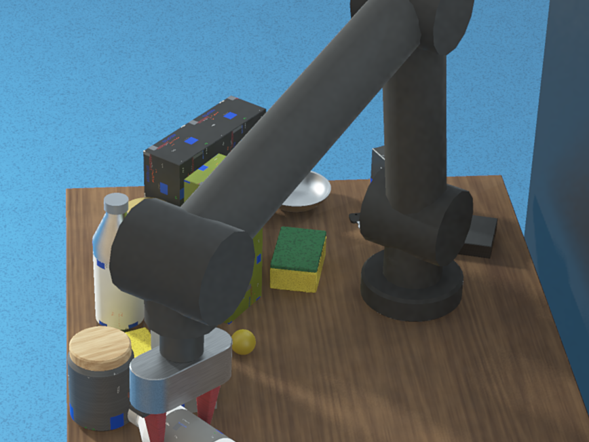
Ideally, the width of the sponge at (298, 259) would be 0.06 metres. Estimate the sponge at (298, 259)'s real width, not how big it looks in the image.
0.07 metres

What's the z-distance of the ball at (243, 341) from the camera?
2.38 metres

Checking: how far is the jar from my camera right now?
2.21 metres

